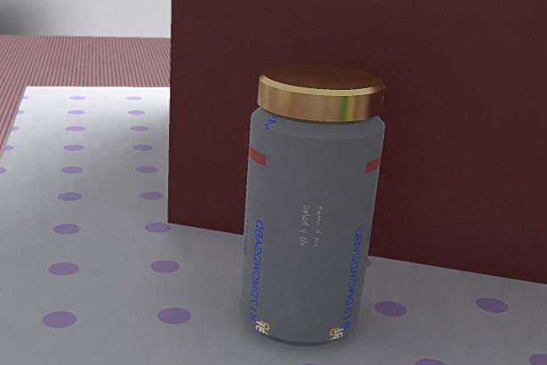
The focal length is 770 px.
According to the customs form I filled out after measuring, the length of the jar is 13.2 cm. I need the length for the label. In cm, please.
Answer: 13.2cm end to end.
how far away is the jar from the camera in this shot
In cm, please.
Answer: Depth: 33.9cm.
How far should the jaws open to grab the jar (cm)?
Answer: 5.8cm wide.
